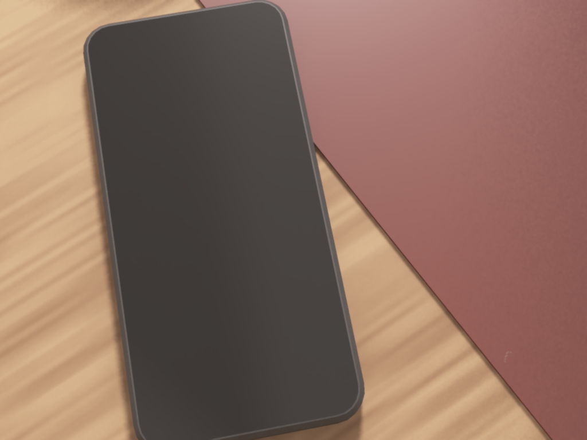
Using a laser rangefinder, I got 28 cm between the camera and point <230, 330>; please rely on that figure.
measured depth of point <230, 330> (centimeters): 28
